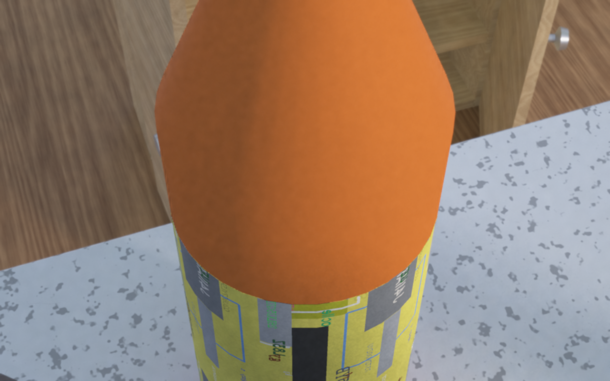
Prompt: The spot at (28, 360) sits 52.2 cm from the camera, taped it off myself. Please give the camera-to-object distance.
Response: 52.2 cm

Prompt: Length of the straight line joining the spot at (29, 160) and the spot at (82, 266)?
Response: 140.1 cm

